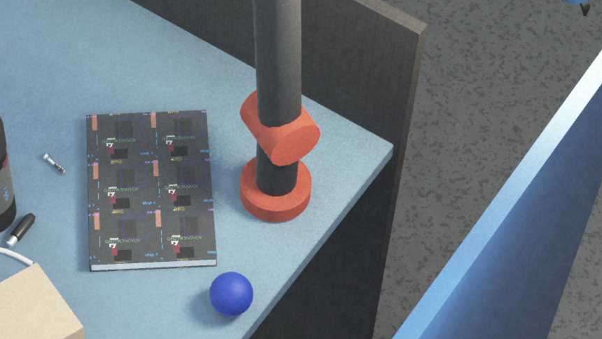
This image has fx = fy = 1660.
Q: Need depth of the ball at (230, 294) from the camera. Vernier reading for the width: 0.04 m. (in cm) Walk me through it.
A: True span ≈ 4.0 cm, as given
Edge pixels: (209, 294), (253, 294)
Apparent span = 253 − 209 = 44 px
Depth = focal length × true span / apparent span = 1660 × 4.0 / 44 = 150.9 cm
